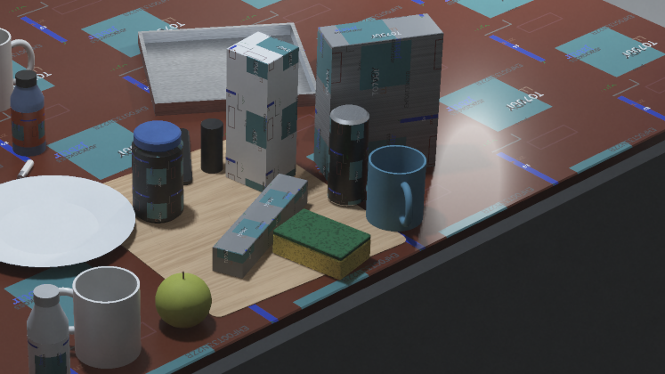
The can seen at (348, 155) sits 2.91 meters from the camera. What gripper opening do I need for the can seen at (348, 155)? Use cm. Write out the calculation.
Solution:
Distance from the camera = 291.0 cm, as given
Edge pixels: (328, 155), (366, 156)
Size in pixels = √((366 − 328)² + (156 − 155)²) = 38 px
Focal length ≈ 2160 px
Actual size = distance from the camera × size in pixels ÷ focal length = 291.0 × 38 ÷ 2160 = 5.1 cm
